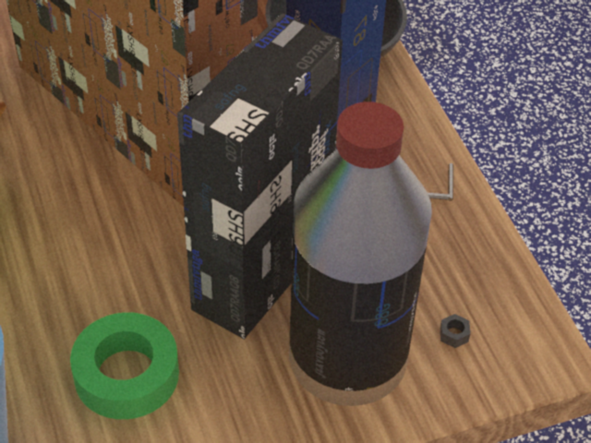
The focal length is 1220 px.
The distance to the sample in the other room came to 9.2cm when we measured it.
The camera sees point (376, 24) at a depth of 73.2cm.
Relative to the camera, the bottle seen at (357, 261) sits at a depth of 57.2cm.
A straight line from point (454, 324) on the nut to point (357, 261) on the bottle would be 14.8cm long.
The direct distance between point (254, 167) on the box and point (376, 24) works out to 17.6cm.
